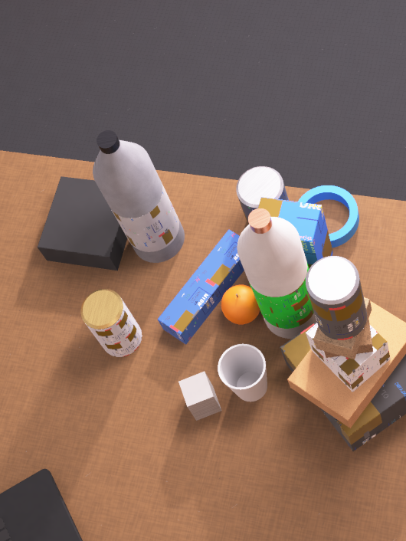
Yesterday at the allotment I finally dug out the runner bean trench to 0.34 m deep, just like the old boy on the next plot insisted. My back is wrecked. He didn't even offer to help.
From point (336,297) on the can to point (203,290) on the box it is 0.4 m.
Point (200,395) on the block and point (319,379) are 0.2 m apart.
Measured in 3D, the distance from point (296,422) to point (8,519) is 0.5 m.
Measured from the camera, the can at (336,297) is 1.4 m away.
